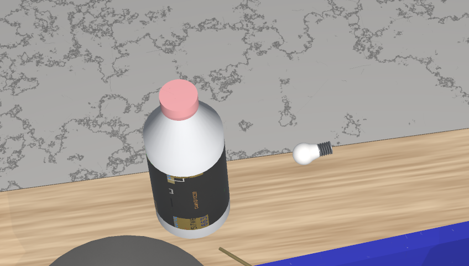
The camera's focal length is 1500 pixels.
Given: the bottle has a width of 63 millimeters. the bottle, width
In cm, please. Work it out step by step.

Physical span: about 6.3 cm (given)
Answer: 6.3 cm
